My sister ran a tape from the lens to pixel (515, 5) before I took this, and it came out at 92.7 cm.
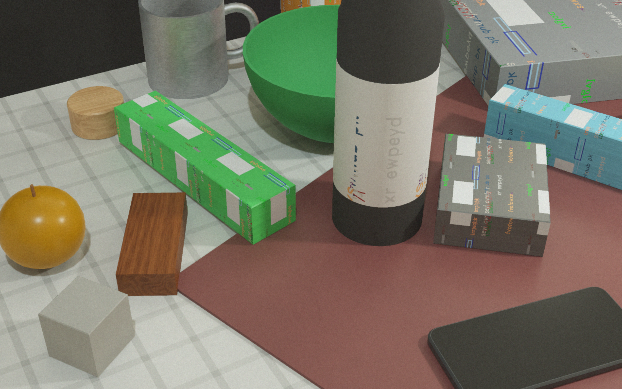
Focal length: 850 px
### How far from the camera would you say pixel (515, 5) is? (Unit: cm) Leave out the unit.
92.7

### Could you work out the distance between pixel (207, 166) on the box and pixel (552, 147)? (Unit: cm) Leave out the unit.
31

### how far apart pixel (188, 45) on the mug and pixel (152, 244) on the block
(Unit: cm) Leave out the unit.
25.7

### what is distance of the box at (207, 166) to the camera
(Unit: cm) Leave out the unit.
70.8

